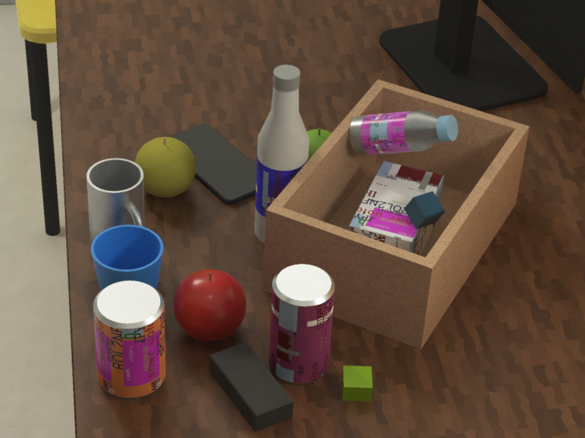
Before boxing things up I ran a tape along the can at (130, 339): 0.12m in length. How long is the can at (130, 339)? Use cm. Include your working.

True span = 12.0 cm (from the question)
So the length is 12.0 cm.
